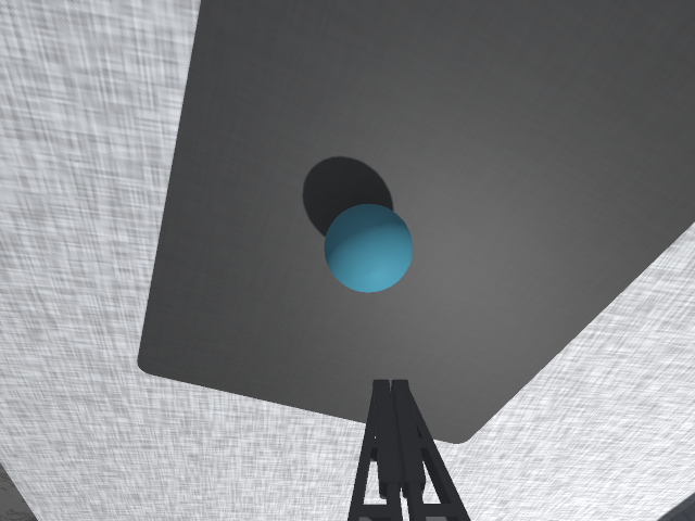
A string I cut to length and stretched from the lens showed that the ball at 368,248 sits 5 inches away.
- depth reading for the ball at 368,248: 5 inches
